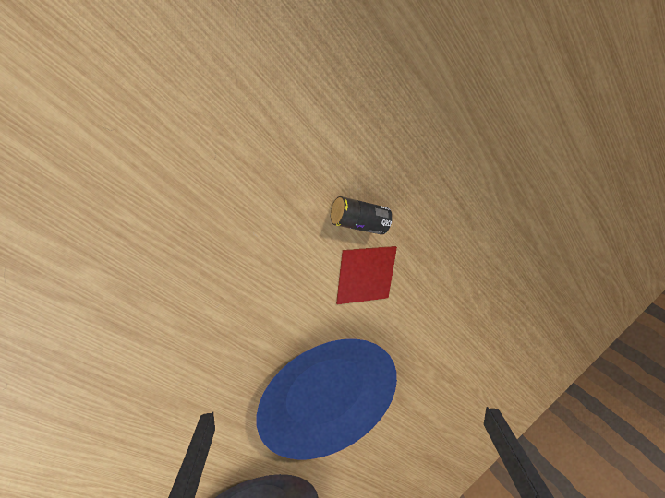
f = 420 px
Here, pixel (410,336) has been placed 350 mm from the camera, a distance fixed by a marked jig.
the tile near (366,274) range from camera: 304 mm
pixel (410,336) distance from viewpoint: 350 mm
